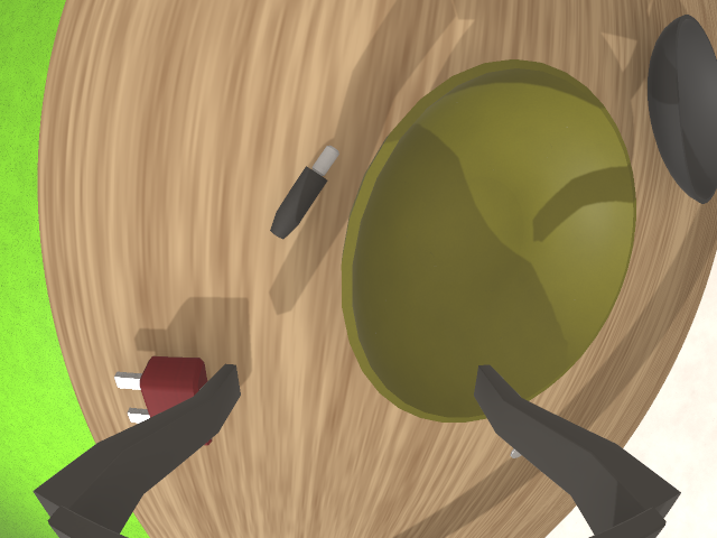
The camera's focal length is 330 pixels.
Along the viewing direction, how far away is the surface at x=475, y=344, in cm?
15 cm
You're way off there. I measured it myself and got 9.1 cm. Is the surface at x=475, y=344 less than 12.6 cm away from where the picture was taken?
yes
